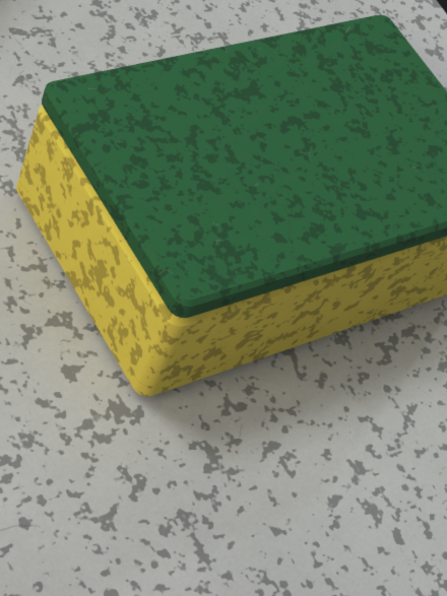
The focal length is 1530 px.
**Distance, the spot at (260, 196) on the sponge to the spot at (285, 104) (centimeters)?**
About 3.1 centimeters, straight-line.

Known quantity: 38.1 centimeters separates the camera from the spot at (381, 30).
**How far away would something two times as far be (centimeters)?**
That would be 76.2 centimeters.

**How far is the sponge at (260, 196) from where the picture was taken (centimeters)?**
The depth is 33.4 centimeters.

